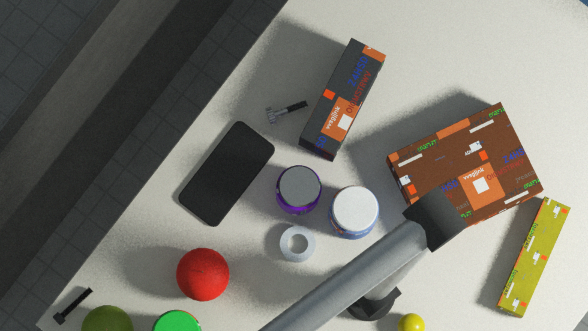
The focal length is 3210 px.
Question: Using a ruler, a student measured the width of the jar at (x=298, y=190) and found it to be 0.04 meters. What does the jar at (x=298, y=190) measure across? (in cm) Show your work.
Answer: Physical size = 4.0 cm (your figure)
No estimate is needed, so the answer is 4.0 cm.
